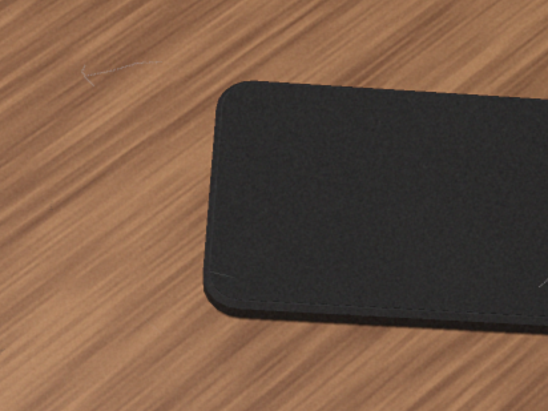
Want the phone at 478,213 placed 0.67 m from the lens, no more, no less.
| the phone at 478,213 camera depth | 0.496 m |
